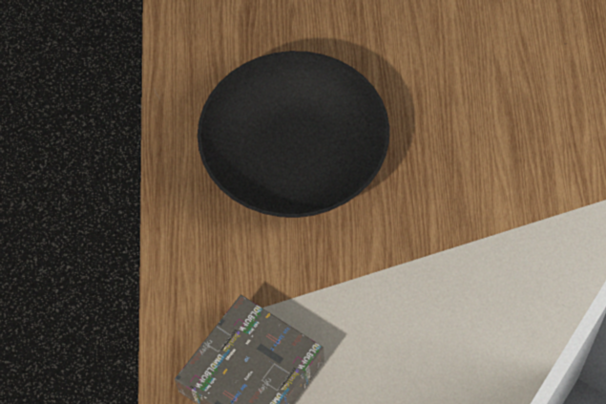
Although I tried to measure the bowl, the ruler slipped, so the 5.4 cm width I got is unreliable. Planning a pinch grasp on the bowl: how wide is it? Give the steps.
Depth: about 108.5 cm
Edge pixels: (198, 134), (388, 134)
Apparent size = 388 - 198 = 190 px
Focal length: about 1350 px
Physical size = depth * apparent size / focal length = 108.5 * 190 / 1350 = 15.3 cm
